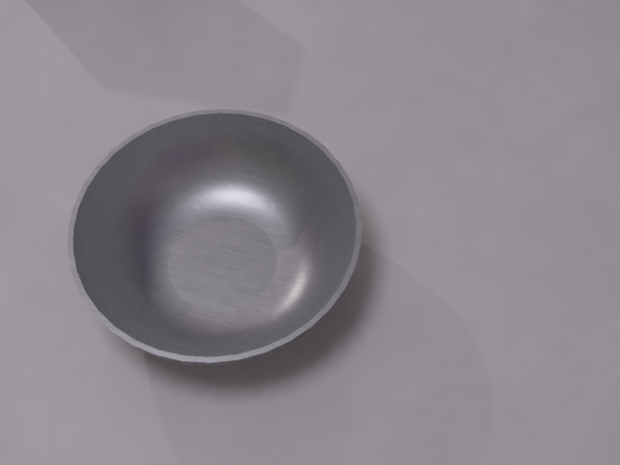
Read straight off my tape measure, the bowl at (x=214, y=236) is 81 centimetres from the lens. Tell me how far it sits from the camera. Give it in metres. It's 0.81 meters.
